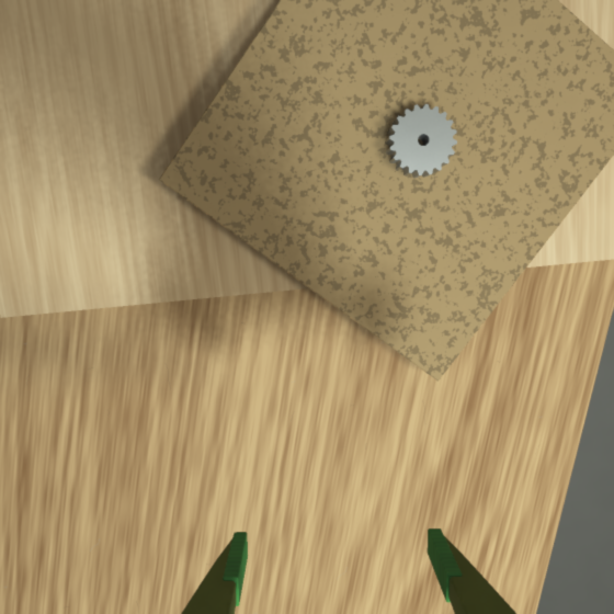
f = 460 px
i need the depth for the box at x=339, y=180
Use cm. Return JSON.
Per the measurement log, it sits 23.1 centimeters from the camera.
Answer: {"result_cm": 23.1}
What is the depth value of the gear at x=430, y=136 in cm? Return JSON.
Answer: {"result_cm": 22}
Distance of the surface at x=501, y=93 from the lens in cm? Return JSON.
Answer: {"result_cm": 22.9}
